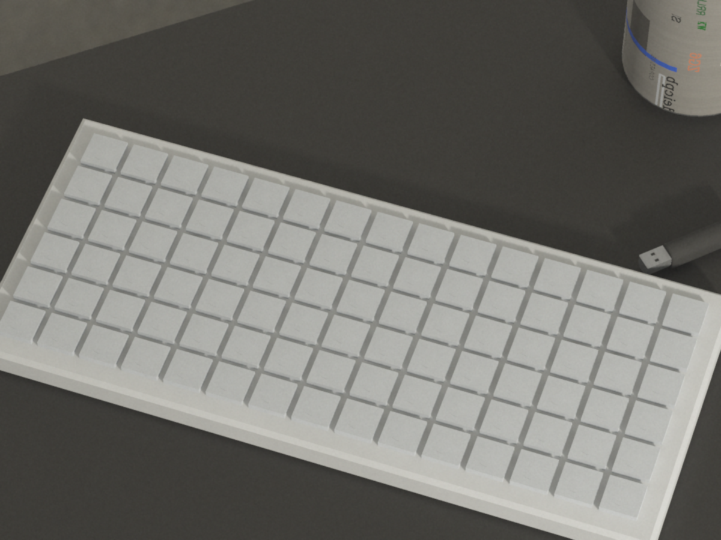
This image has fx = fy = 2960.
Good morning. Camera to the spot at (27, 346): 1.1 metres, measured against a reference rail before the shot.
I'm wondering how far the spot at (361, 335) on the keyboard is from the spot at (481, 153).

0.11 metres

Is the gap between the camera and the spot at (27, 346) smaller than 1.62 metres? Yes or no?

Yes

